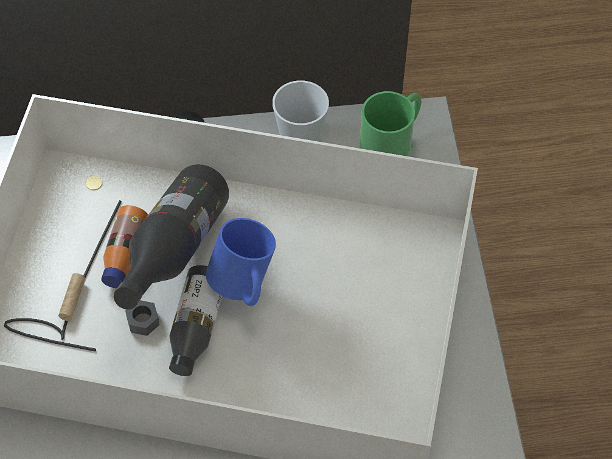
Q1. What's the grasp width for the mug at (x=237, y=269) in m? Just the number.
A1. 0.07

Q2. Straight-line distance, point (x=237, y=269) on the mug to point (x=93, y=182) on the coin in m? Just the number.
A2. 0.31

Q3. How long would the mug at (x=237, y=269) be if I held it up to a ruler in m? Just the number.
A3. 0.1

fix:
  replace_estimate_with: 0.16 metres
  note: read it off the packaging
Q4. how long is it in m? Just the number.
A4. 0.16

